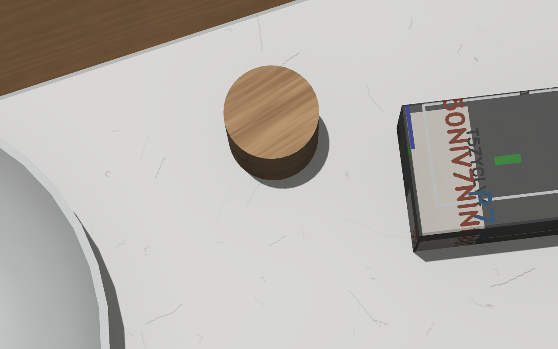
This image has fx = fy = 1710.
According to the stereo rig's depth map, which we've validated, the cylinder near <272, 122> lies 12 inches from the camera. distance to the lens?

12 inches

